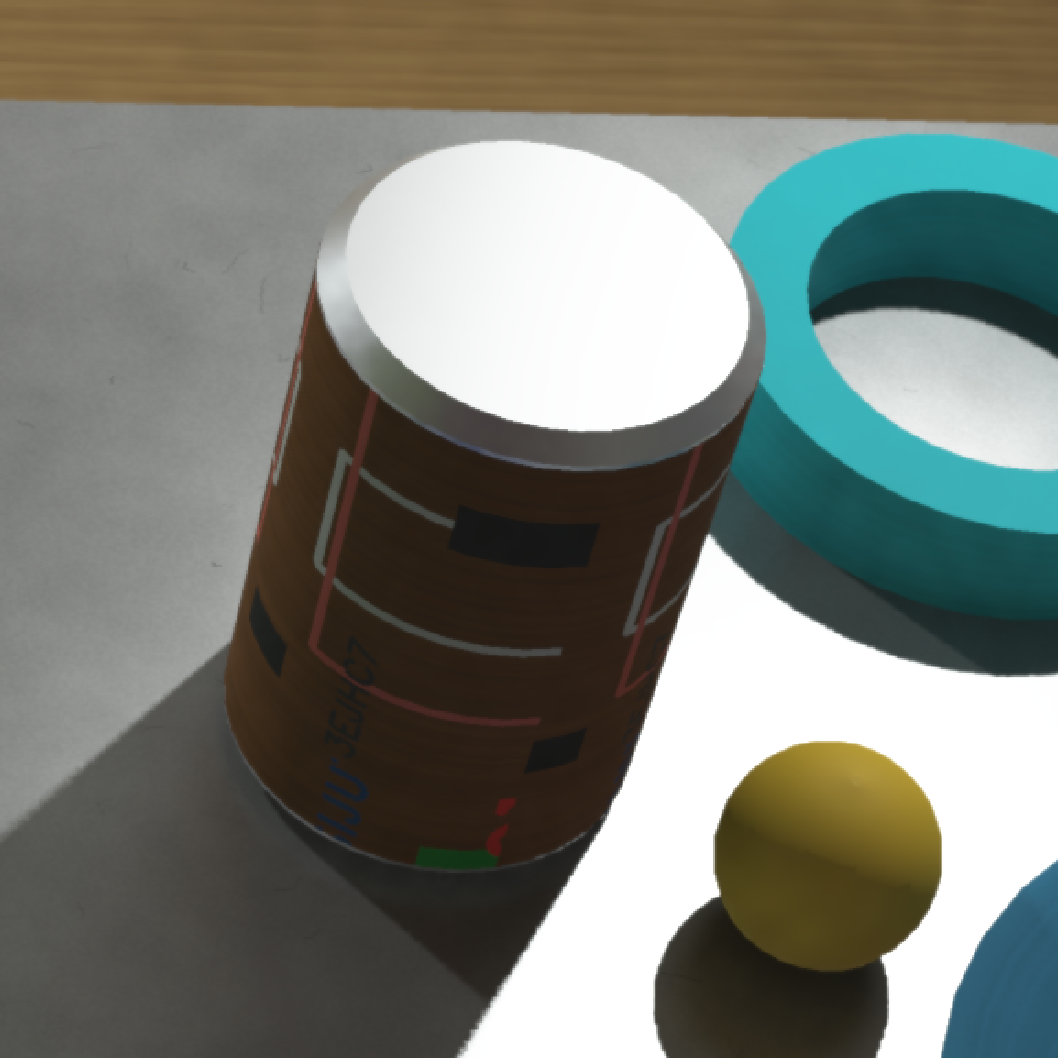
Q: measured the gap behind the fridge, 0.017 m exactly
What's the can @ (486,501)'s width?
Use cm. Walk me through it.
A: Depth ≈ 75.2 cm
Endpoints: (271, 459), (699, 555)
Apparent span = sqrt((699 - 271)^2 + (555 - 459)^2) = 439 px
Focal length ≈ 4580 px
Physical span = depth * apparent span / focal length = 75.2 * 439 / 4580 = 7.2 cm
